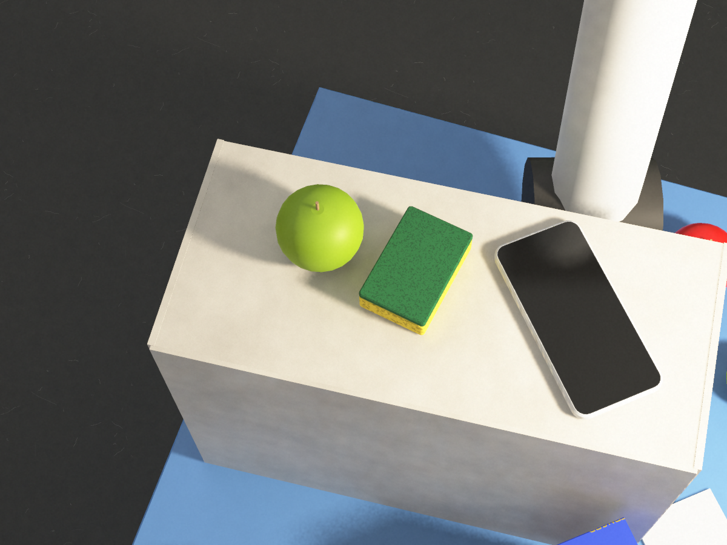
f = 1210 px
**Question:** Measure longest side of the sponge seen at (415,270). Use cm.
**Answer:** 9.1cm

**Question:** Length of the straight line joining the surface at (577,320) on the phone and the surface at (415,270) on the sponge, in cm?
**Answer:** 13.1cm

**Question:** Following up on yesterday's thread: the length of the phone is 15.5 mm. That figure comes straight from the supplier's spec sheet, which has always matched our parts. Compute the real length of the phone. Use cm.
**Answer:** 15.5 mm can't be right. It looks like about 15.5cm.

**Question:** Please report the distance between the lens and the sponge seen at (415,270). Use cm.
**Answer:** 93.6cm

